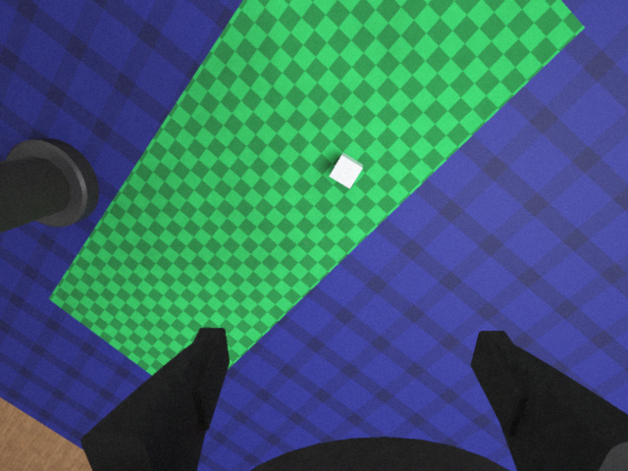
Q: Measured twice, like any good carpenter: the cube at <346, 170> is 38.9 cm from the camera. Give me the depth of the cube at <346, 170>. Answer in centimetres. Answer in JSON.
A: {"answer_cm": 38.9}
